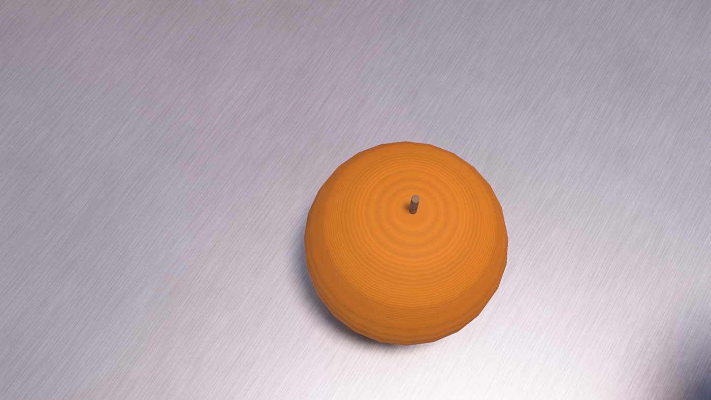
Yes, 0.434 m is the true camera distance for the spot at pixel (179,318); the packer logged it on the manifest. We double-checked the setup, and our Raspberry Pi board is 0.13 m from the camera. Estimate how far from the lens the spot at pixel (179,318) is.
0.434 m.
